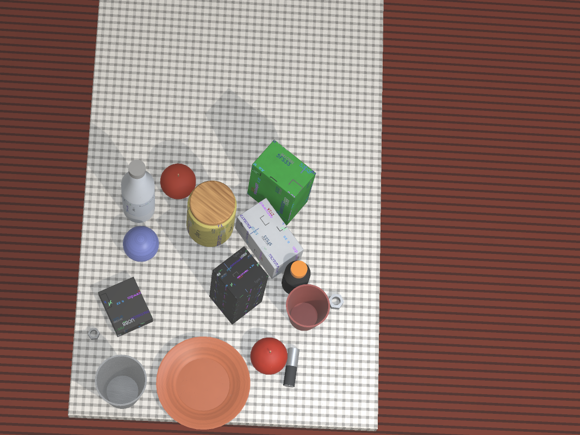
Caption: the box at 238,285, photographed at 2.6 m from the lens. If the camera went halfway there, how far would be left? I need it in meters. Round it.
1.3

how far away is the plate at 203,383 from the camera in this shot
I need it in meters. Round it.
2.7

